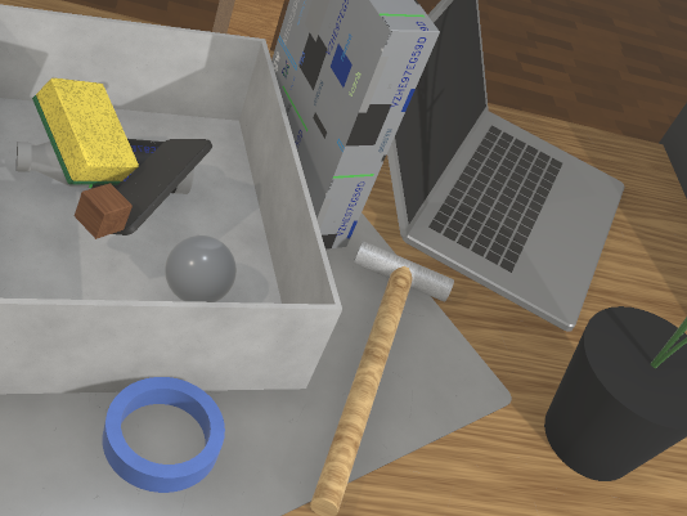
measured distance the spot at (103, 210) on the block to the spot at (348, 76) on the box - 26.5cm.
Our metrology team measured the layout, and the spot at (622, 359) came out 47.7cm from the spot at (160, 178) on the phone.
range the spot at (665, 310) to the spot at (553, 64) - 250.2cm.
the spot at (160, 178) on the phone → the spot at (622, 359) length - 47.7cm.
